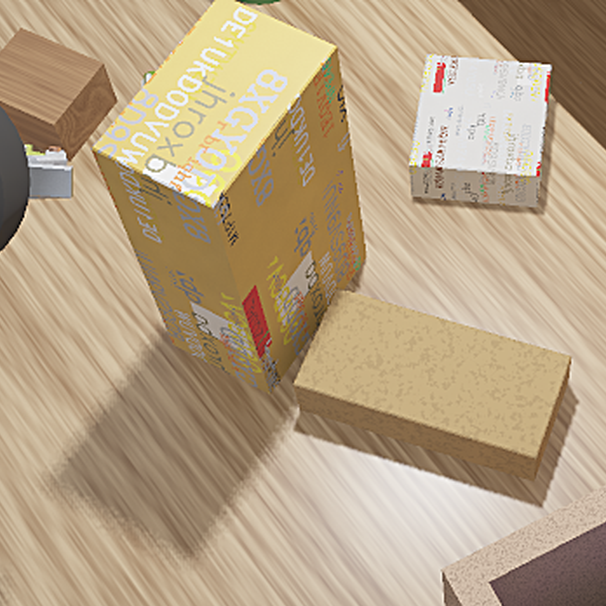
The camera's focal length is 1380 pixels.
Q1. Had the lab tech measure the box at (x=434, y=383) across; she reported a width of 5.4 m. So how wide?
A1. About 0.066 m, going by the photo. Is 5.4 m a typo?

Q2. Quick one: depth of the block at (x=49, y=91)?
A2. 0.771 m.

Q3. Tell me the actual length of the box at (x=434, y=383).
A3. 0.13 m.

